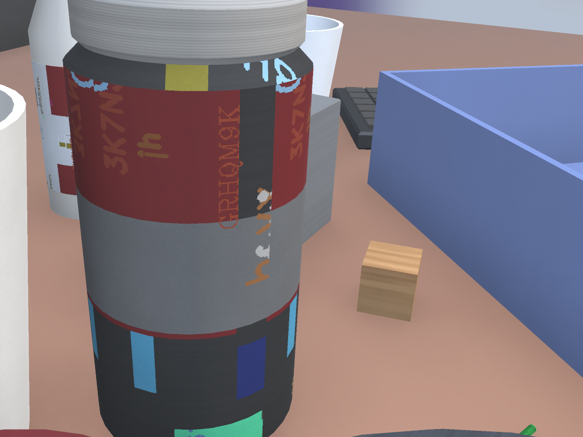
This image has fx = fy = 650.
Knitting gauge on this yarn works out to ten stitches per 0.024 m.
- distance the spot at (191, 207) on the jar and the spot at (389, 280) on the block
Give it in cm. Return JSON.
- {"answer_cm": 14}
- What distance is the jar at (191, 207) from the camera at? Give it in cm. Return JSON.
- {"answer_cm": 16.4}
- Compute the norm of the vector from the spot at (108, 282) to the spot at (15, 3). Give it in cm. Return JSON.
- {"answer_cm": 65.6}
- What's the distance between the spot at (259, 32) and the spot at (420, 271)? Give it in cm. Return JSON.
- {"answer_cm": 20.3}
